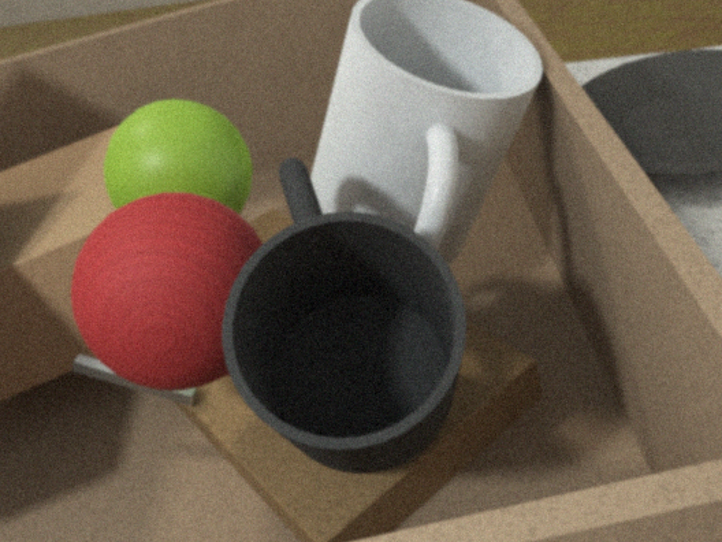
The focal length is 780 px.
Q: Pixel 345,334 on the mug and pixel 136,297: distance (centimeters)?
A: 8.4
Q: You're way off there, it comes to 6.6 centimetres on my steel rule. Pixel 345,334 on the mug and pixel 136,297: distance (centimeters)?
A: 6.6
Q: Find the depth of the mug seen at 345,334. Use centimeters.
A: 23.6
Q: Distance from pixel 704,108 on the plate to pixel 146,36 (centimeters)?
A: 26.6
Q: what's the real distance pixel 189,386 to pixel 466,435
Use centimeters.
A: 8.3
